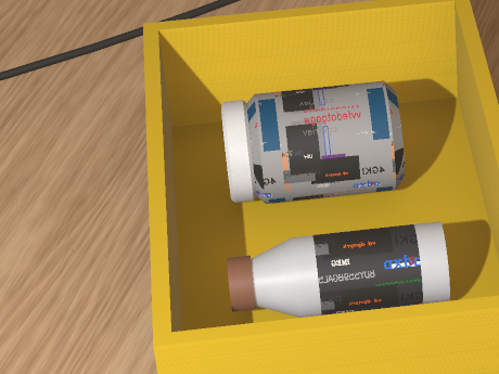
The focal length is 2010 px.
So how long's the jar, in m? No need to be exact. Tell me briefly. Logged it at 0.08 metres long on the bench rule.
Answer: 0.08 metres end to end.
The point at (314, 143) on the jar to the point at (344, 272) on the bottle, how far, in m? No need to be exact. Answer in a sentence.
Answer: I get 0.08 metres.
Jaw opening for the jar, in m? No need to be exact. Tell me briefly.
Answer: 0.05 metres
